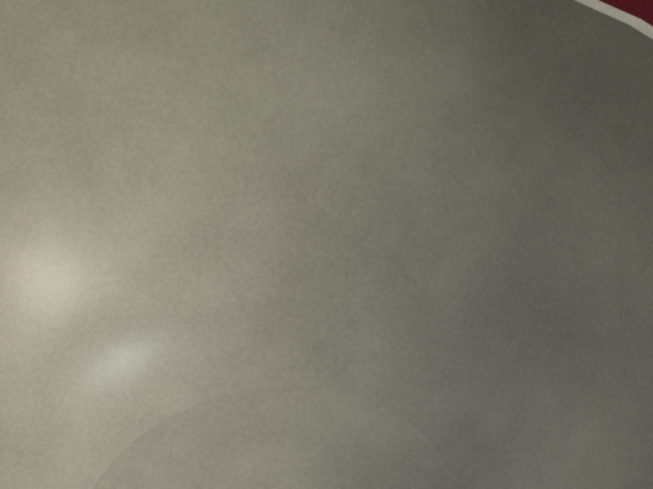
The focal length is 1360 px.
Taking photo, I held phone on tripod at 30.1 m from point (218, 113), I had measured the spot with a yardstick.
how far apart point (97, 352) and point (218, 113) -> 5.9 centimeters
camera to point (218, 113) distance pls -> 30.1 m can't be right. It looks like about 30.1 centimeters.
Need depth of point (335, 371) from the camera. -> 29.3 centimeters
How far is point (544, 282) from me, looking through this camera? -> 27.8 centimeters
